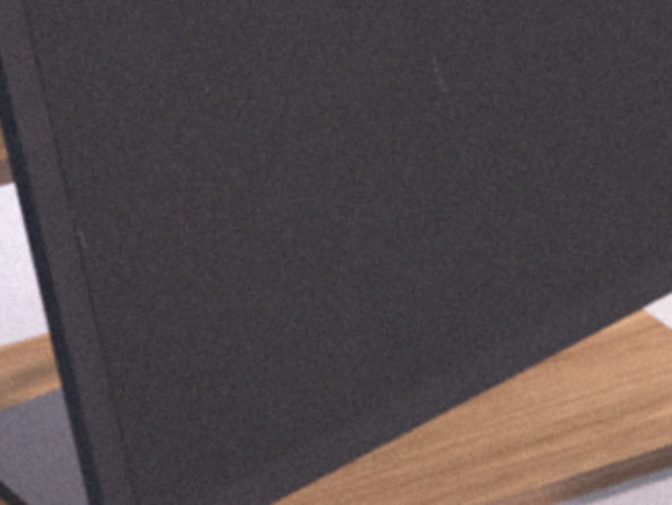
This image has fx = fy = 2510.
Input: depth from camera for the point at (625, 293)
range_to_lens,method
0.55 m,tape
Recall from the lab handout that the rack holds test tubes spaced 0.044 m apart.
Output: The stated value is 0.55 m.
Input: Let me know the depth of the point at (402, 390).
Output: Depth: 0.513 m.
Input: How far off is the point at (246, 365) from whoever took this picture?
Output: Depth: 0.486 m.
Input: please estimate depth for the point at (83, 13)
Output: The depth is 0.449 m.
